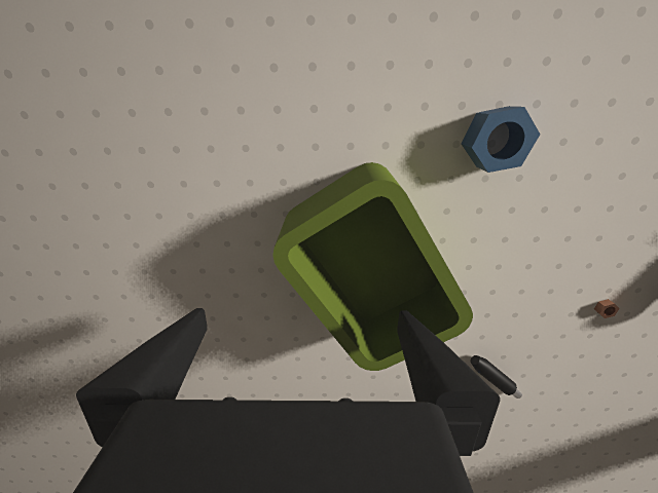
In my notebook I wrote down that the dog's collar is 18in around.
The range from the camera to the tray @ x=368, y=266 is 7.1in.
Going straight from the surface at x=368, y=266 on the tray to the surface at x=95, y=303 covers 6.7in.
